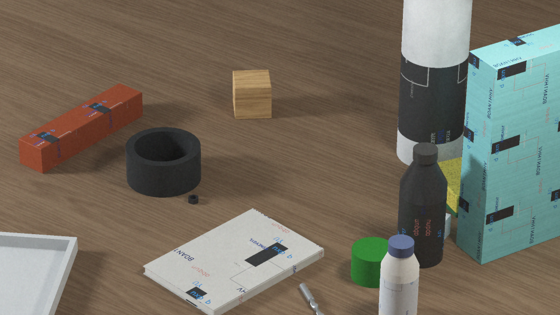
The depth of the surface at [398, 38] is 280 cm.
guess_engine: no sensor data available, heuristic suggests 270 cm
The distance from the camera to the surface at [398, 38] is 280 cm.
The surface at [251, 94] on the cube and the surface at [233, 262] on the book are 36 cm apart.
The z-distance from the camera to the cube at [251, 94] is 257 cm.
